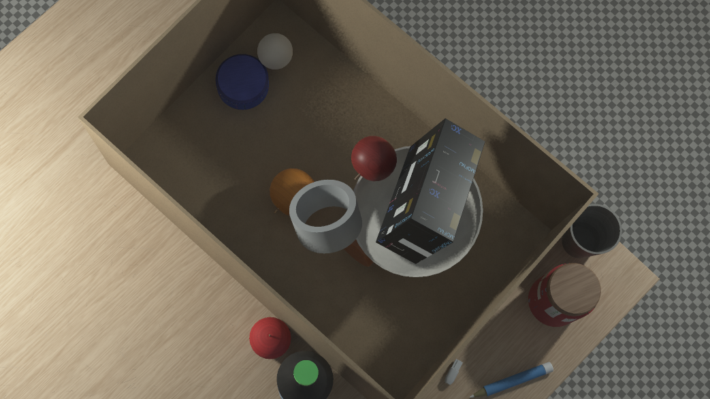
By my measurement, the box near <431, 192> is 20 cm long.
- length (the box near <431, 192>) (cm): 20
